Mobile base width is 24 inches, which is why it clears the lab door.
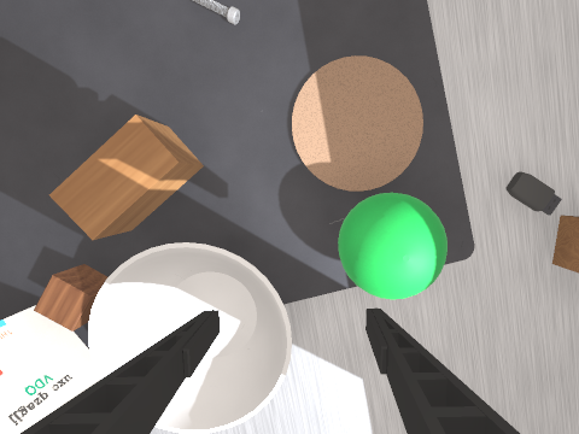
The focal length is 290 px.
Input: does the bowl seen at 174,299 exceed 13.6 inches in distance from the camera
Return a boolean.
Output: False
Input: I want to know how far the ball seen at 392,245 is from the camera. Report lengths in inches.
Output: 5.9 inches
